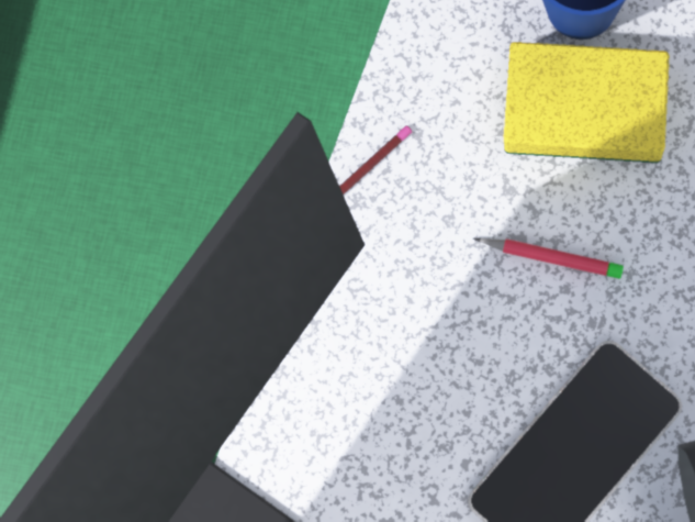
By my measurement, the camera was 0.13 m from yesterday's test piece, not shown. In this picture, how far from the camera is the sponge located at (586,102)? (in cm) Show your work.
Actual span ≈ 7.8 cm
Endpoints: (583, 157), (590, 46)
Apparent span = √((590 − 583)² + (157 − 46)²) = 111 px
Focal length ≈ 2030 px
Distance = focal length × actual span ÷ apparent span = 2030 × 7.8 ÷ 111 = 142.6 cm
